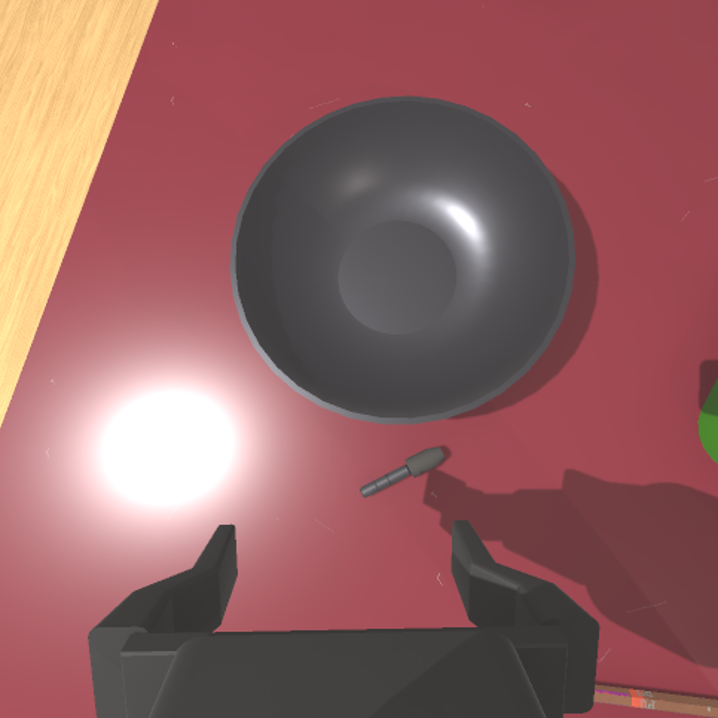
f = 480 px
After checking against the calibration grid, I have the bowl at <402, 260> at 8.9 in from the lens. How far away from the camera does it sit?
8.9 in
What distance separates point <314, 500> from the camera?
8.6 in
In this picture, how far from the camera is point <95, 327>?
9.4 in
